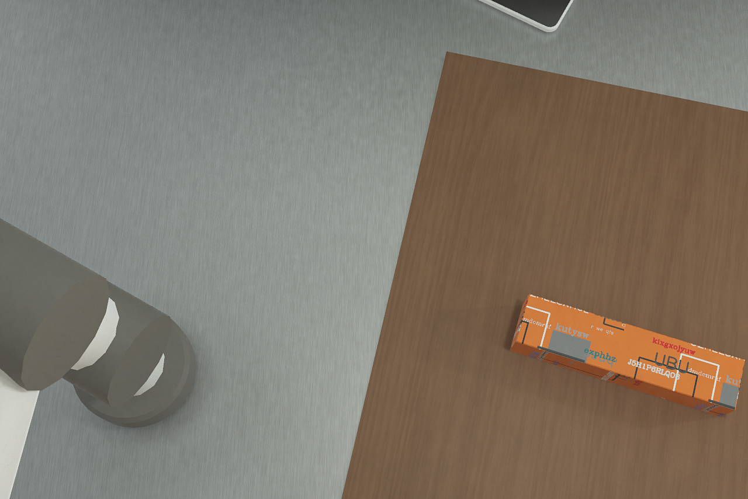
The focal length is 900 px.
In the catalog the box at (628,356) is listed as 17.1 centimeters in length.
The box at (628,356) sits 68 centimeters from the camera.
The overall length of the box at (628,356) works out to 17.1 centimeters.
